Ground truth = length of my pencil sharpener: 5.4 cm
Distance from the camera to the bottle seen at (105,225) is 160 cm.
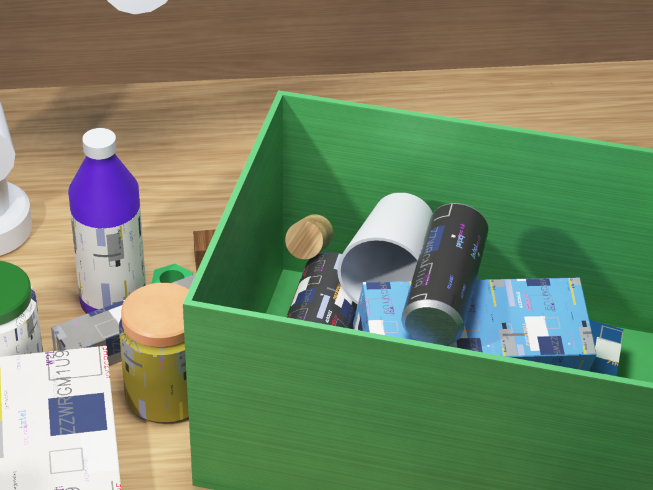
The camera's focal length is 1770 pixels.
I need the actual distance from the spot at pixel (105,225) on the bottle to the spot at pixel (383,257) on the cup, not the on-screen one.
25 cm
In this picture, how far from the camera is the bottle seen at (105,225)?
160 cm
